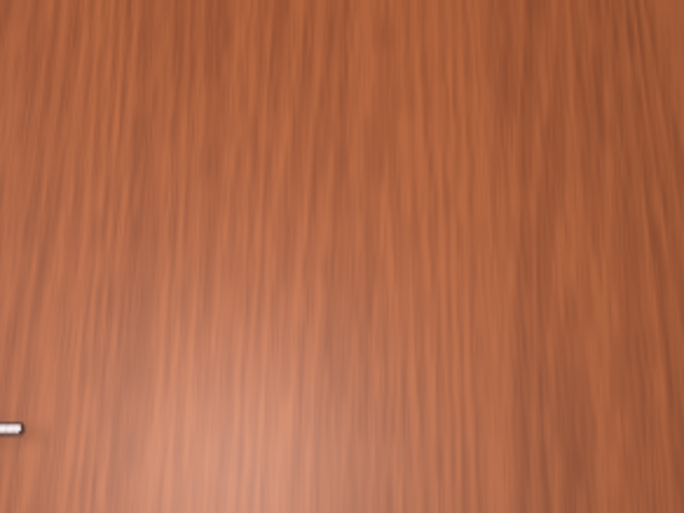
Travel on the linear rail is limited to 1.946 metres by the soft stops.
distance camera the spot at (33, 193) 0.261 metres
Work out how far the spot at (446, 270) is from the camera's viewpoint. 0.258 metres
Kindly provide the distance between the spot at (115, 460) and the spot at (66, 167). 0.095 metres
